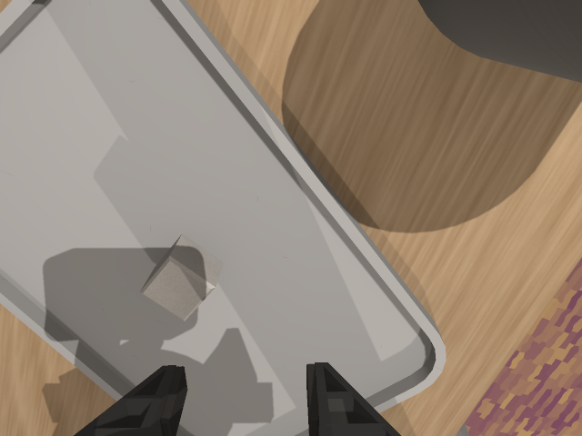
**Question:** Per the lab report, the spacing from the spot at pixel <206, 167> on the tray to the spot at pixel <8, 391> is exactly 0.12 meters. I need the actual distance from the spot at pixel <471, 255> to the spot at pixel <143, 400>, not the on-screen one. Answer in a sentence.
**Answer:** The 3D distance between the spot at pixel <471, 255> and the spot at pixel <143, 400> comes to 0.109 meters.

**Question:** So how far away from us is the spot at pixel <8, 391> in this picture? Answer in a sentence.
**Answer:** The camera sees the spot at pixel <8, 391> at a depth of 0.17 meters.

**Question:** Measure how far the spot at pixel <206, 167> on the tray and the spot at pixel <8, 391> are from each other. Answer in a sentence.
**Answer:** Measured point to point, the spot at pixel <206, 167> on the tray and the spot at pixel <8, 391> are 0.12 meters apart.

